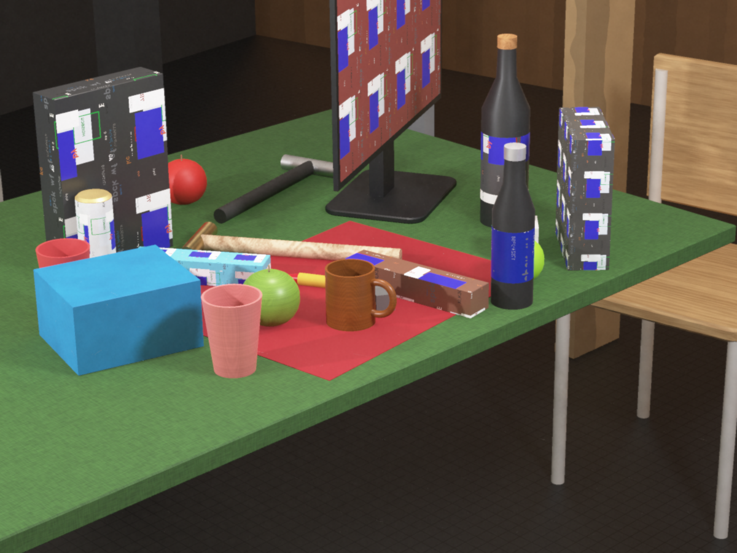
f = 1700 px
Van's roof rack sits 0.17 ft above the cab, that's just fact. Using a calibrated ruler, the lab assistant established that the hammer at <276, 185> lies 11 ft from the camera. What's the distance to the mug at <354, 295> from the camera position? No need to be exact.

9 ft

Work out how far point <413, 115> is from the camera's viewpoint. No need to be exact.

11 ft

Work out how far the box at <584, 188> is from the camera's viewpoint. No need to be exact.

10 ft

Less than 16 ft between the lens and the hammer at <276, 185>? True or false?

True

